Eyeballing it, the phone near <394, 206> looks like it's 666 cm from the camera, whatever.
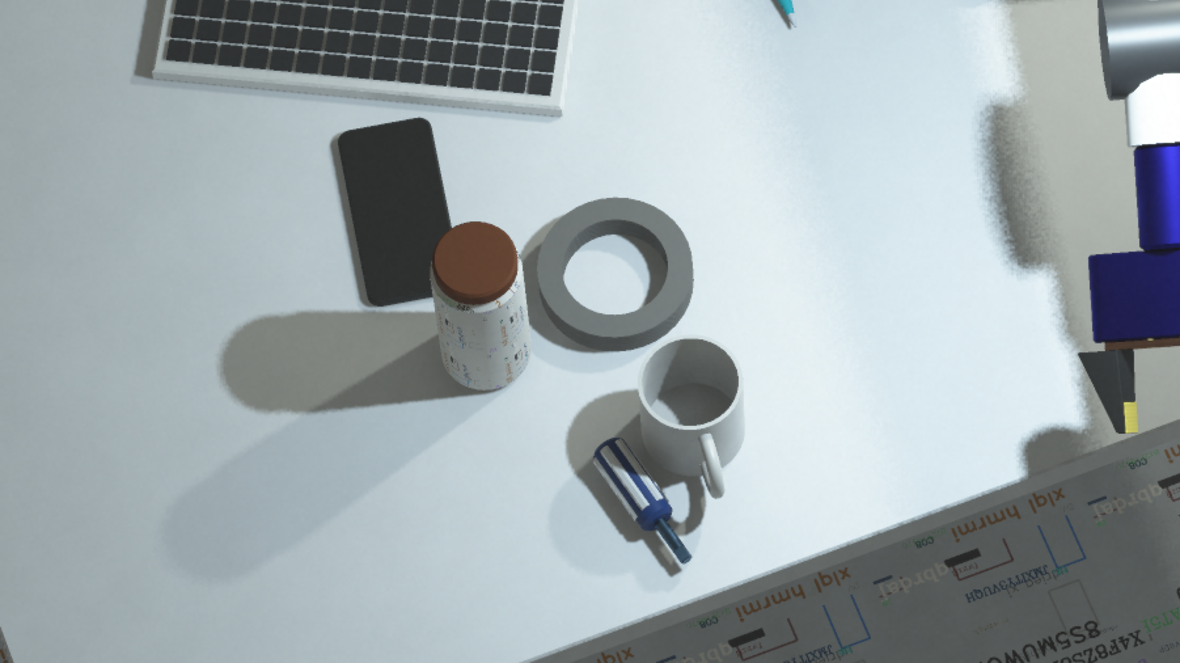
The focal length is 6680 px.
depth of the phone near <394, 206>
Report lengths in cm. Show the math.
Actual size ≈ 6.9 cm
Edges: (352, 220), (446, 202)
Apparent size = sqrt((446 - 352)^2 + (220 - 202)^2) = 96 px
Depth = focal length * actual size / apparent size = 6680 * 6.9 / 96 = 480.1 cm
